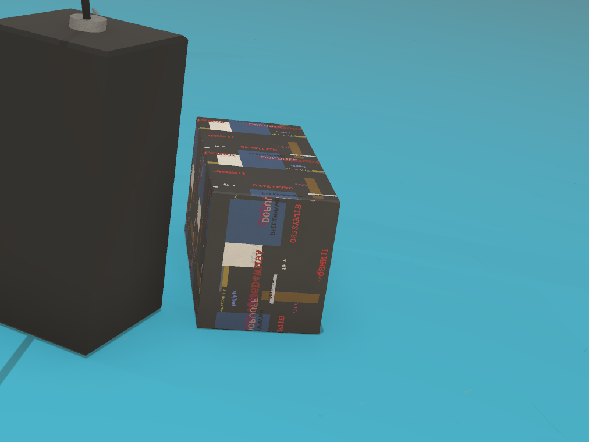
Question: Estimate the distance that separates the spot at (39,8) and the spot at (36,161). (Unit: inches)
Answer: 33 inches.

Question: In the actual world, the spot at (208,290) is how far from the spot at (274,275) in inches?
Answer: 1.4 inches.

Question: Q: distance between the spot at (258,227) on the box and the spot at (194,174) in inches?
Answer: 4.3 inches.

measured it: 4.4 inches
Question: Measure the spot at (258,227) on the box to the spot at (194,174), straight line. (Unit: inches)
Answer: 4.4 inches.

